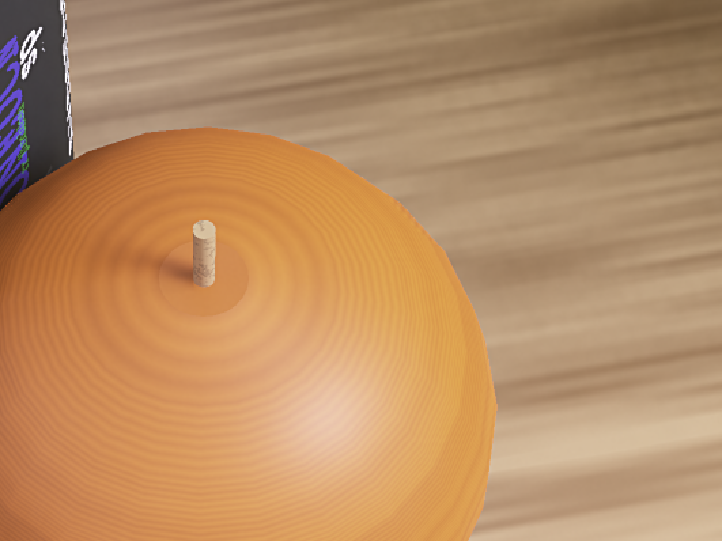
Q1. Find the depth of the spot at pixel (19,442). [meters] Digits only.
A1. 0.365

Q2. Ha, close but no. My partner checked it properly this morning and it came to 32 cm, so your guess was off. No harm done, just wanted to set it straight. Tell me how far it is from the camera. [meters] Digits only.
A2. 0.32

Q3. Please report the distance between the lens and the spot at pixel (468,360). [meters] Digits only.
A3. 0.334

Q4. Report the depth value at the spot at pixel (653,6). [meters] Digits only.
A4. 0.412

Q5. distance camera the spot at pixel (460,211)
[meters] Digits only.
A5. 0.395

